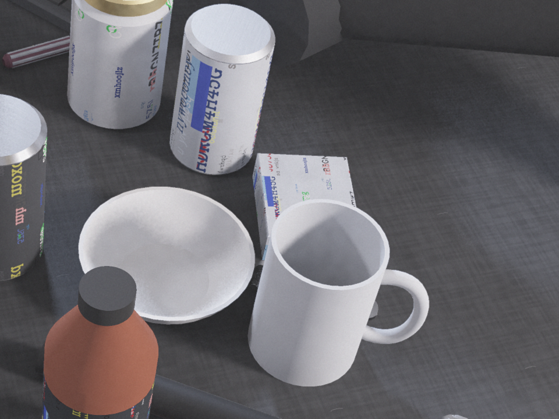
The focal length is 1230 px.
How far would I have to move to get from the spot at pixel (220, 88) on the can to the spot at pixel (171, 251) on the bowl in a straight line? 12.3 cm
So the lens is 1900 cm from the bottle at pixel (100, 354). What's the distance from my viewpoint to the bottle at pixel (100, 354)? It looks closer to 65.3 cm, so I'd double-check that 1900 cm.
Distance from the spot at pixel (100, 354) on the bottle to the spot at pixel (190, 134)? 31.2 cm
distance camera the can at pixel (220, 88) 89.2 cm
